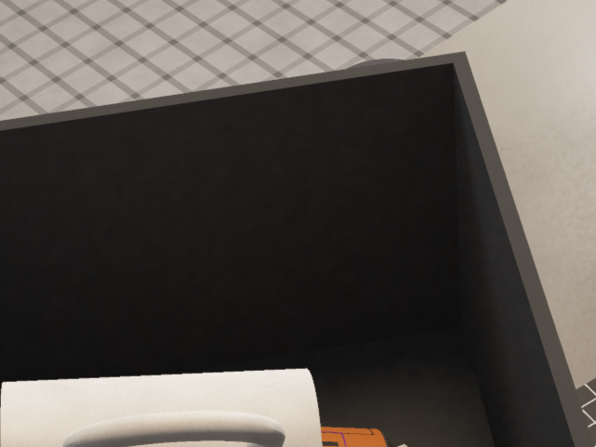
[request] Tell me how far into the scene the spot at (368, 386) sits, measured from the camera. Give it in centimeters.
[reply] 82
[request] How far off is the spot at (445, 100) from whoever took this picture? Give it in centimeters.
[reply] 74
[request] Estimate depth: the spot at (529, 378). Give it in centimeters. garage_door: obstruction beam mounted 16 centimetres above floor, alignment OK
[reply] 65
